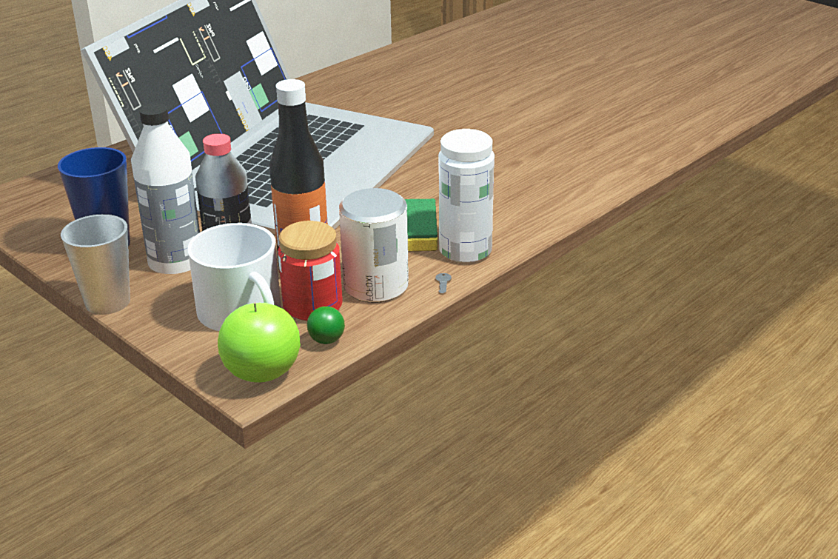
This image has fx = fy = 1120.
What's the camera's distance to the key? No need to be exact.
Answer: Approximately 1.3 meters
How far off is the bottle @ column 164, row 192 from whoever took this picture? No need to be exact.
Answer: Approximately 1.2 meters
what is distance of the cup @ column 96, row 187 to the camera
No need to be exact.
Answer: Approximately 1.3 meters
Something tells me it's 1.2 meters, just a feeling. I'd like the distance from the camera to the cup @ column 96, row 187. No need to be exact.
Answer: Approximately 1.3 meters
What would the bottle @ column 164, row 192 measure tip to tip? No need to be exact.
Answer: Approximately 0.2 meters
